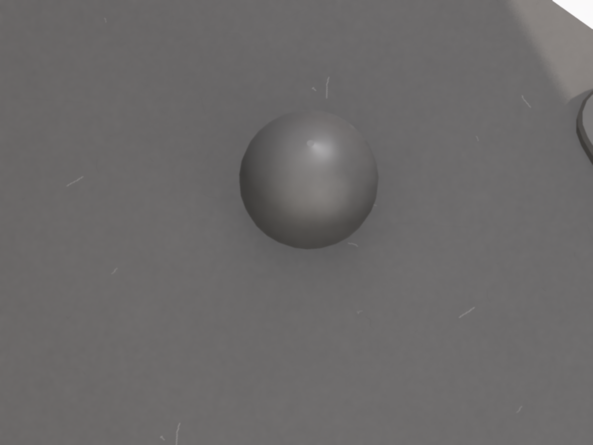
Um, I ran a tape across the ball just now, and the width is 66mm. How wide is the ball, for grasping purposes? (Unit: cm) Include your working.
Physical size = 6.6 cm (as stated)
So the width is 6.6 cm.
